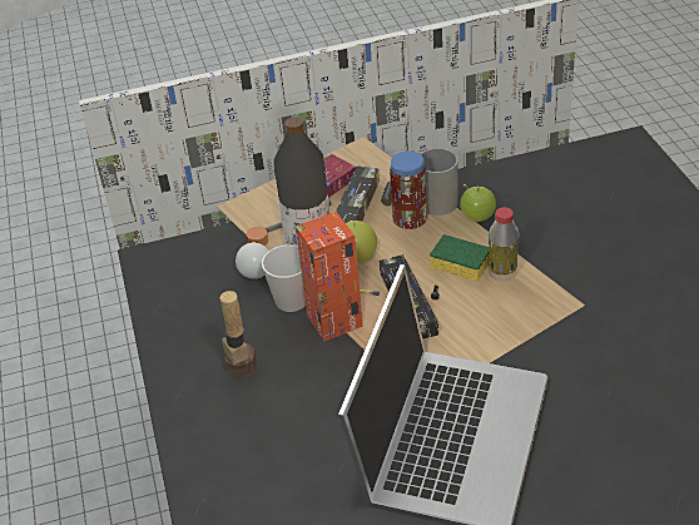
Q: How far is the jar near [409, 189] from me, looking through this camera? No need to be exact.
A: 2 m
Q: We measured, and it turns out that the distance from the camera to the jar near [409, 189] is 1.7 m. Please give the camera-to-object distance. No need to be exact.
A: 1.7 m
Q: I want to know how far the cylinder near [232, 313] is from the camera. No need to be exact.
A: 1.5 m
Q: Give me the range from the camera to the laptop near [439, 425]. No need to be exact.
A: 1.4 m
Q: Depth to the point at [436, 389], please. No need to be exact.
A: 1.5 m
